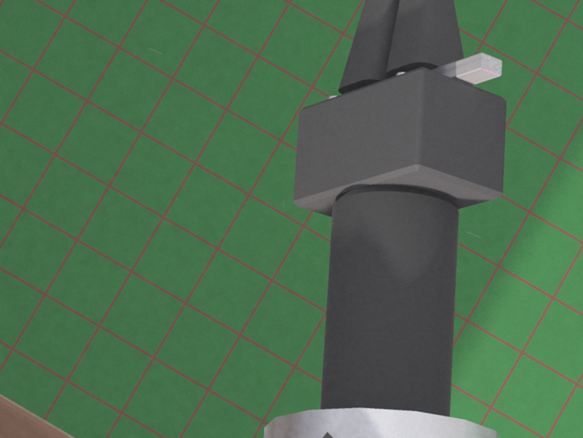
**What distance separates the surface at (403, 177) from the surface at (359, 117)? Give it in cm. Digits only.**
3.1

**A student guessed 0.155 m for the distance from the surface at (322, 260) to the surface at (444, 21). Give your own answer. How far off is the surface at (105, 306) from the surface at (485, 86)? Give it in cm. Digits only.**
38.3

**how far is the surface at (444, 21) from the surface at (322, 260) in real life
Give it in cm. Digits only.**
125.3

